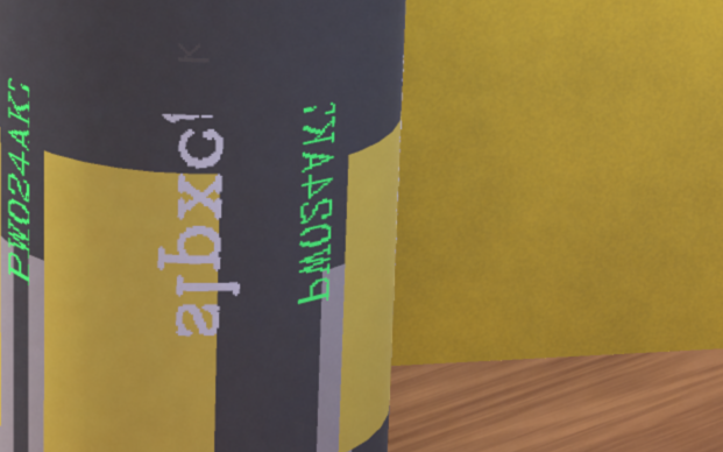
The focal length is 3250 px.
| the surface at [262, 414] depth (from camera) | 507 millimeters |
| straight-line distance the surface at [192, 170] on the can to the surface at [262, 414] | 42 millimeters |
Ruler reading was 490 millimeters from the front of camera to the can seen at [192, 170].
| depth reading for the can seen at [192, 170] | 490 millimeters |
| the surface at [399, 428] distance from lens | 584 millimeters |
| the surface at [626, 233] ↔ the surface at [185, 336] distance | 137 millimeters |
